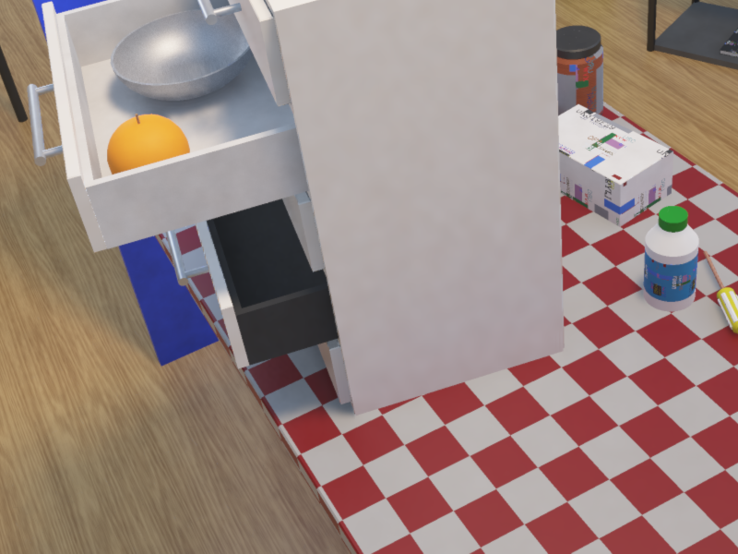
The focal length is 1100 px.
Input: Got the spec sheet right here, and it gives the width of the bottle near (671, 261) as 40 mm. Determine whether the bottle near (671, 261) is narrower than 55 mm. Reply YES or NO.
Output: YES.
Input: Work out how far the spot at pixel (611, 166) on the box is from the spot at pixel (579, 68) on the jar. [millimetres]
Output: 139
